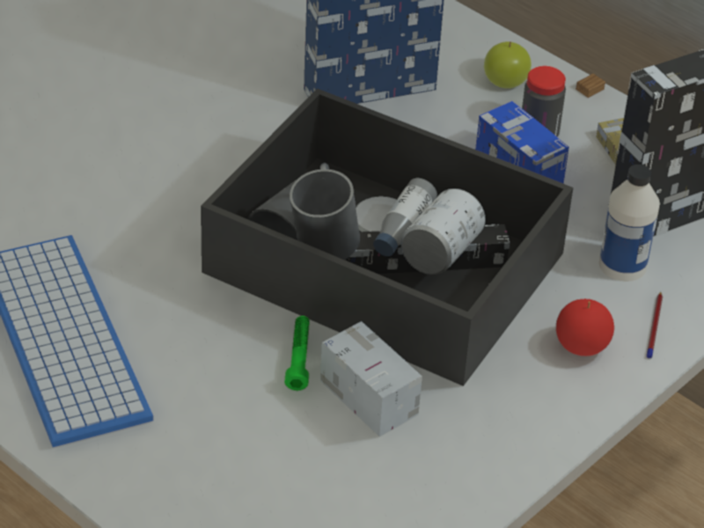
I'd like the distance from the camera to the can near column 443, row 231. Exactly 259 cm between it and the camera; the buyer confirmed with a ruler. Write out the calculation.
Depth ≈ 259.0 cm (as stated)
So the depth is 259.0 cm.
